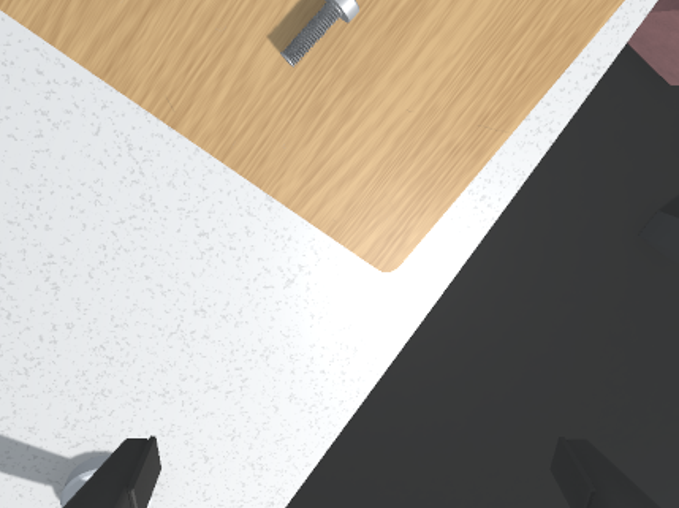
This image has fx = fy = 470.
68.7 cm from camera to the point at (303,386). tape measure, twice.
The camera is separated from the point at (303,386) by 68.7 cm.
